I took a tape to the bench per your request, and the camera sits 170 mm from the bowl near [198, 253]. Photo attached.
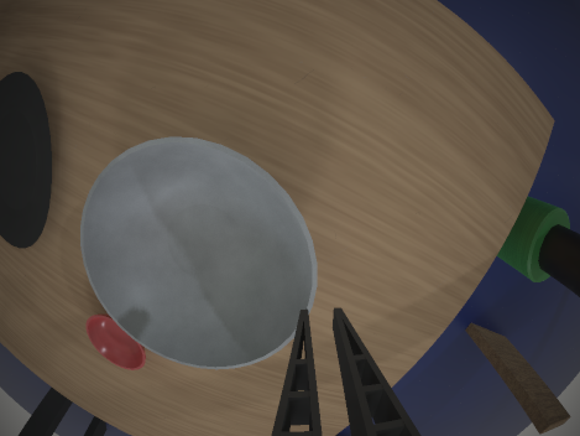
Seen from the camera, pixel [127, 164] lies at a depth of 118 mm.
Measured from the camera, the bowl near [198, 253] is 170 mm away.
